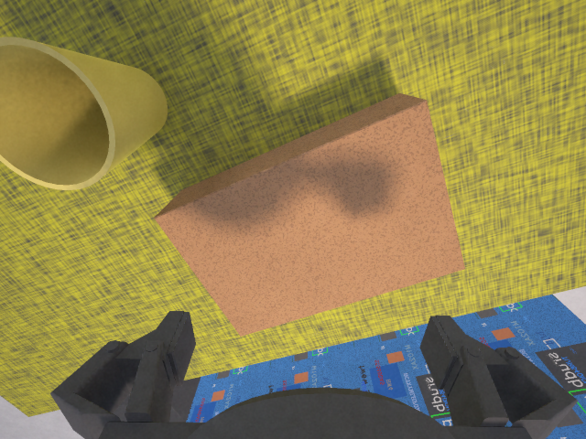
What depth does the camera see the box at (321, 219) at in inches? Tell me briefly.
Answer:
7.9 in from the camera.
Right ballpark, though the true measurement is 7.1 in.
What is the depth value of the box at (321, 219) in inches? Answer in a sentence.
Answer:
The camera is 7.1 in from the box at (321, 219).
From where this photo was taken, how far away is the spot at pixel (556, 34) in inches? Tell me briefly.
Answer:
Depth: 6.8 in.
